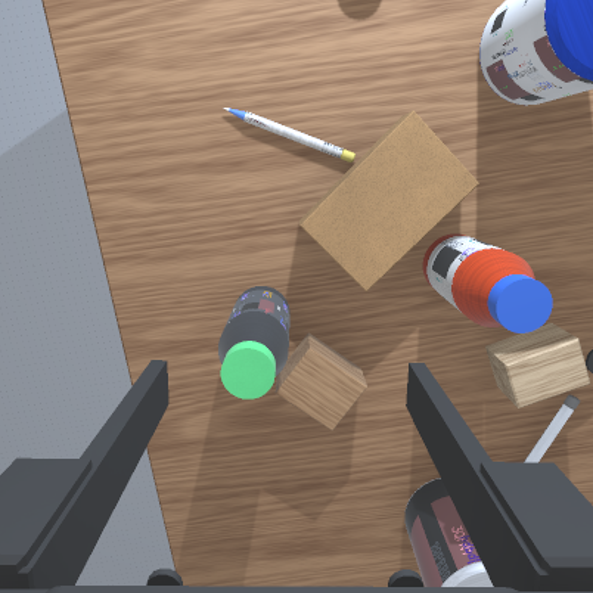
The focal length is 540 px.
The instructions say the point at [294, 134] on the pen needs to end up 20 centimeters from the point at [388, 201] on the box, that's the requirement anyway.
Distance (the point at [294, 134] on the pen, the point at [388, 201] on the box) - 9 centimeters
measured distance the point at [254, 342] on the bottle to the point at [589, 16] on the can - 24 centimeters
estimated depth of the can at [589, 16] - 28 centimeters
